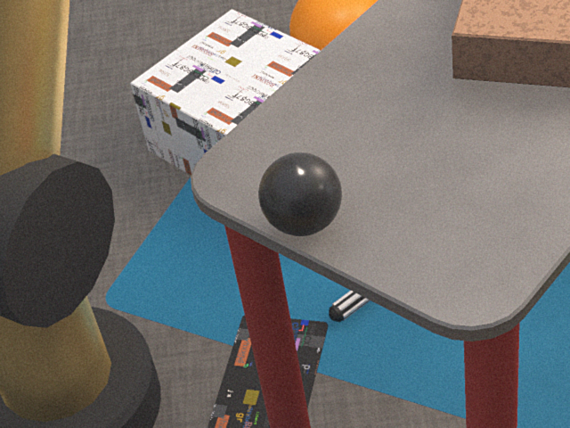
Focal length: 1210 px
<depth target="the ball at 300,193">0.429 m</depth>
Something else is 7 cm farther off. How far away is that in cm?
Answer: That comes to 49.9 cm.
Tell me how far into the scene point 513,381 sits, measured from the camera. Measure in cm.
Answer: The depth is 45.3 cm.
